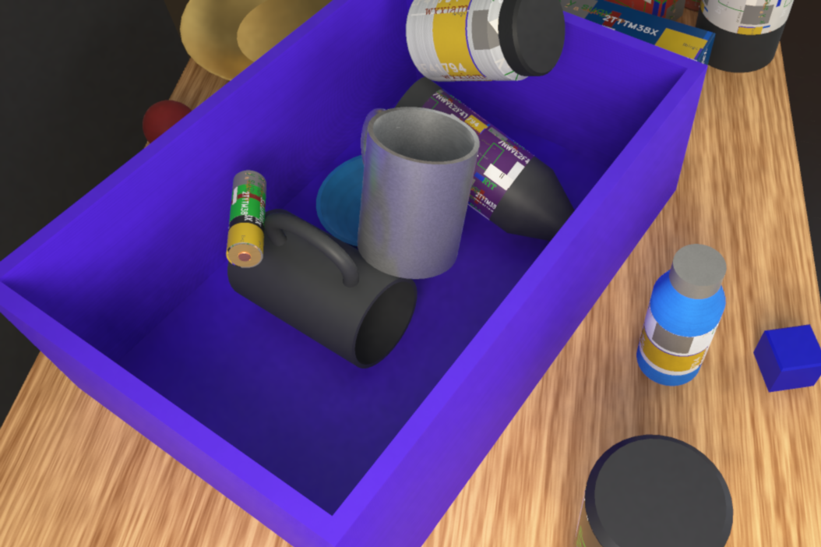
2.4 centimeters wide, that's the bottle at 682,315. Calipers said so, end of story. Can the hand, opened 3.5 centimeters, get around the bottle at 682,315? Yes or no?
Yes
